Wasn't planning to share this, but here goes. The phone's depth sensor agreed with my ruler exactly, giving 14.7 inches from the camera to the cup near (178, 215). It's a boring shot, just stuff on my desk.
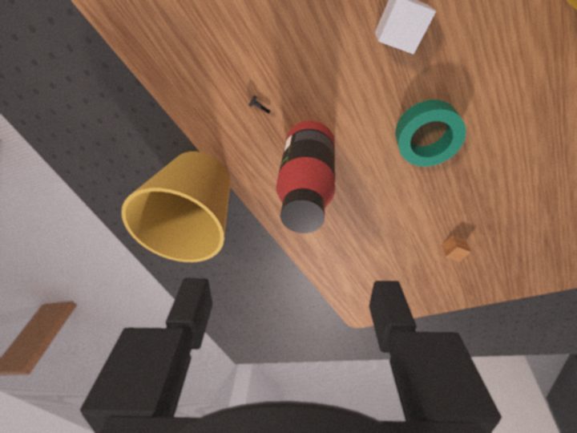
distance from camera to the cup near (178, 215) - 14.7 inches.
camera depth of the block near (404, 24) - 9 inches.
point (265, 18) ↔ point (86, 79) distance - 7.5 inches.
